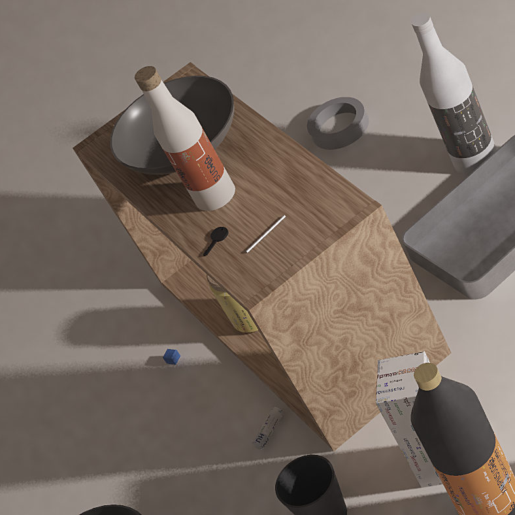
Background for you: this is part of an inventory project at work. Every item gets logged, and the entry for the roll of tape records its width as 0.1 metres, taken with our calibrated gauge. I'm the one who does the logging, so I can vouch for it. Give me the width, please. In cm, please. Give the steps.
Physical size ≈ 10.0 cm (as stated)
There's nothing to calculate: the width is 10.0 cm.
